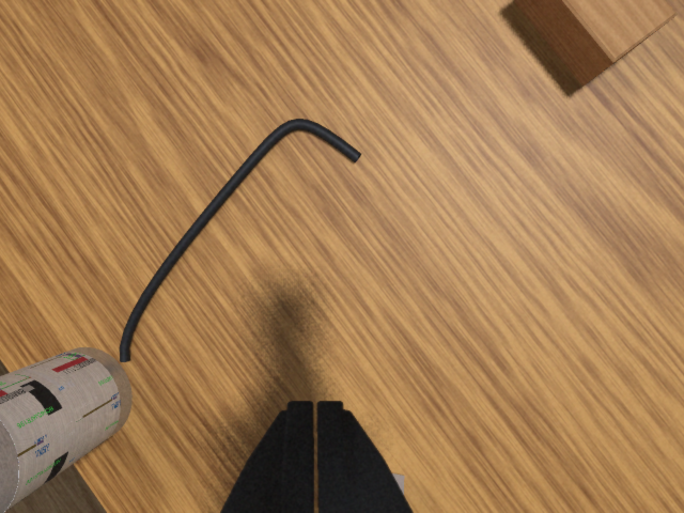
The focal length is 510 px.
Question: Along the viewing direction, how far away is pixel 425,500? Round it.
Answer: 33 cm

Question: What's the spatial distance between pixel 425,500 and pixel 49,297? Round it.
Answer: 29 cm

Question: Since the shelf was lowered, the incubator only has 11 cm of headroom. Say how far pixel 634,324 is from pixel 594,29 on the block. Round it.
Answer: 16 cm

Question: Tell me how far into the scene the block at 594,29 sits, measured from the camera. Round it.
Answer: 25 cm

